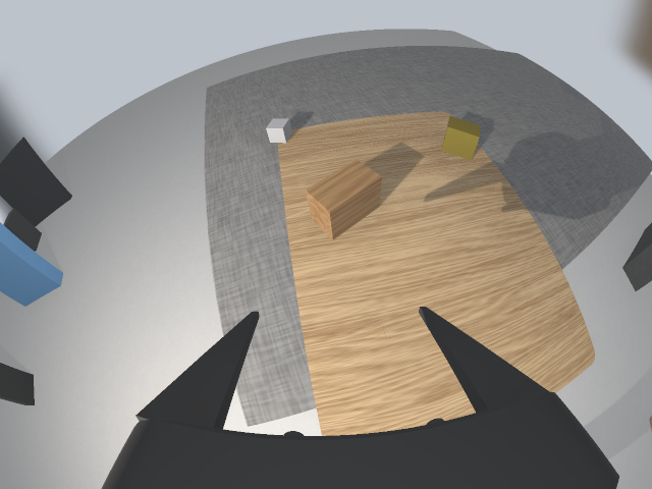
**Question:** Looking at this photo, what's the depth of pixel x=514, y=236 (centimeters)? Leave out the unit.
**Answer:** 23.8

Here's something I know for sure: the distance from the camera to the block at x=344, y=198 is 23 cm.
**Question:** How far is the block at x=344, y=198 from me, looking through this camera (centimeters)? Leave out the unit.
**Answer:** 23

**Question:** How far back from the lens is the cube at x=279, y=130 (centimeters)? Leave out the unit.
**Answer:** 34

